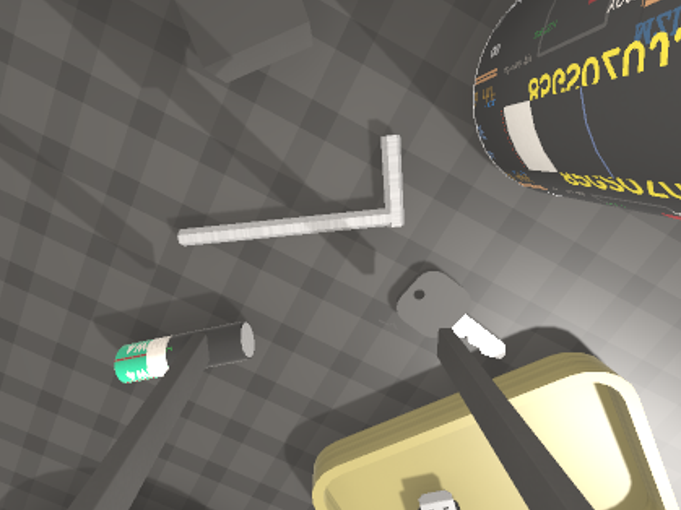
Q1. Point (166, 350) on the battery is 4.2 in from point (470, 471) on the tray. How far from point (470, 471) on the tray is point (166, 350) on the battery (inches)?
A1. 4.2 in.

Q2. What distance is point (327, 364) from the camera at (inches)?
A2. 4.2 in.

